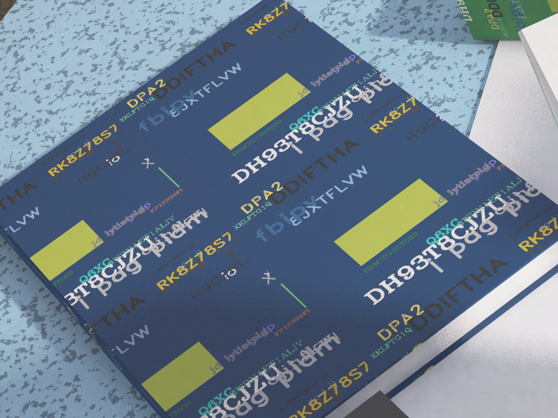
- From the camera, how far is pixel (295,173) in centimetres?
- 78 cm
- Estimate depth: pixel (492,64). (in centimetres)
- 80 cm
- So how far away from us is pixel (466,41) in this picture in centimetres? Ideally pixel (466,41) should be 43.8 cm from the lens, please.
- 81.9 cm
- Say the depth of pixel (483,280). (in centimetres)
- 70.7 cm
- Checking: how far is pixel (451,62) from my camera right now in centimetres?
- 81.4 cm
